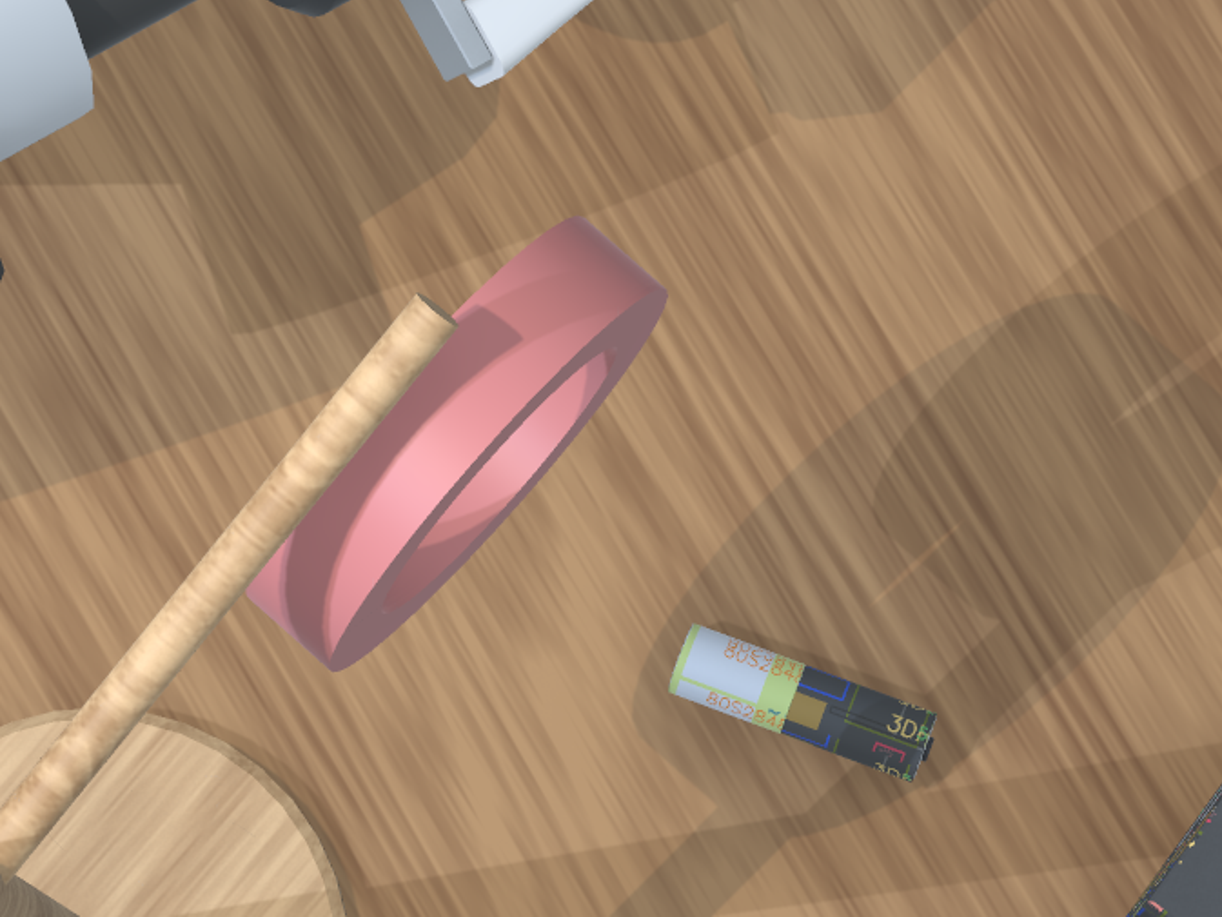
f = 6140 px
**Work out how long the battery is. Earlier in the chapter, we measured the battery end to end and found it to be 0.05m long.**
The span of the battery along its longest direction is 0.05m.

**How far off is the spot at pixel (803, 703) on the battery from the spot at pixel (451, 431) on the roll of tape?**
In the real scene, the spot at pixel (451, 431) on the roll of tape and the spot at pixel (803, 703) on the battery are separated by 0.21m, point to point.

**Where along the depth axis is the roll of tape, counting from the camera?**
In camera coordinates, the roll of tape has a depth of 0.97m.

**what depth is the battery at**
The camera is separated from the battery by 1.16m.

